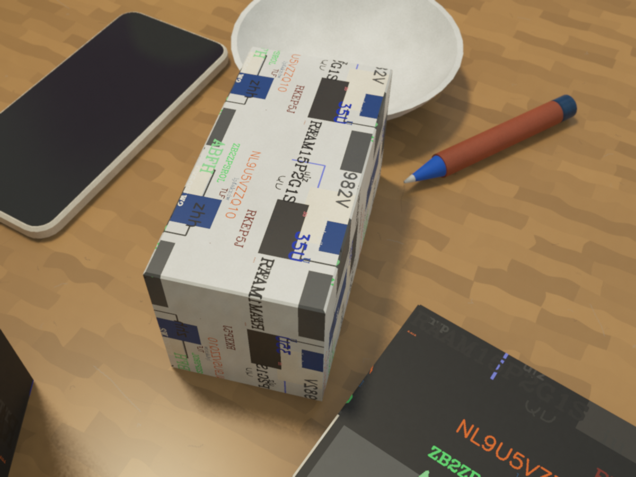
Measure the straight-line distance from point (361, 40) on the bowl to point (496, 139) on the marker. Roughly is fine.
About 11 centimeters.

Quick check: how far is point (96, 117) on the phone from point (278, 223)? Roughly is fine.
About 17 centimeters.

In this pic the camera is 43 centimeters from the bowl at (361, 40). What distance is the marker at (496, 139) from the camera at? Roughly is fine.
About 37 centimeters.

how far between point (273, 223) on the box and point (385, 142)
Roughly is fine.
About 14 centimeters.

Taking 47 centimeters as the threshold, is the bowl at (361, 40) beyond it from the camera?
No.

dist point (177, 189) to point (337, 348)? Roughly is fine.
About 12 centimeters.

